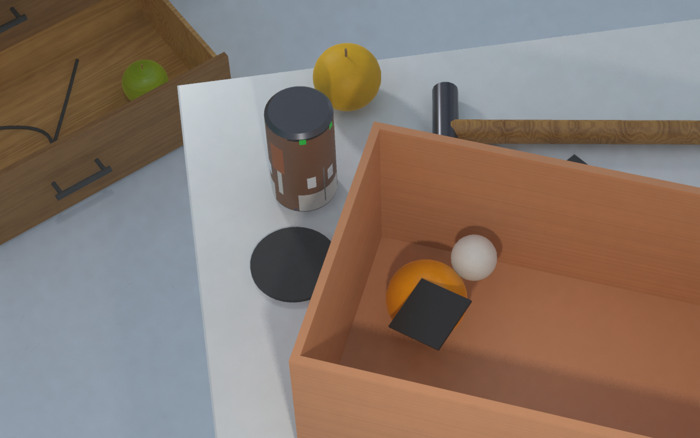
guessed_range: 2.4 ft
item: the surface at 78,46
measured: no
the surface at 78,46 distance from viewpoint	9.7 ft
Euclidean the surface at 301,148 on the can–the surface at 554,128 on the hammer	0.9 ft
